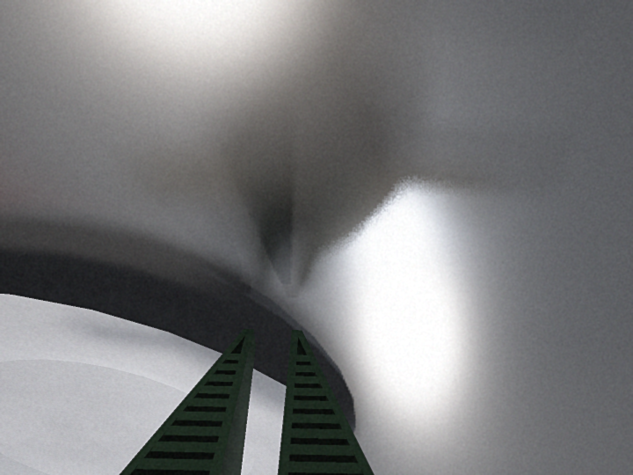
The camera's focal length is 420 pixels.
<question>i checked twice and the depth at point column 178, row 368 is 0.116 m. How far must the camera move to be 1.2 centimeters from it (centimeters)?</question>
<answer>10.4 centimeters</answer>
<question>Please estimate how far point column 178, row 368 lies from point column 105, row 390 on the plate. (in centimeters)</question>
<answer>4.6 centimeters</answer>
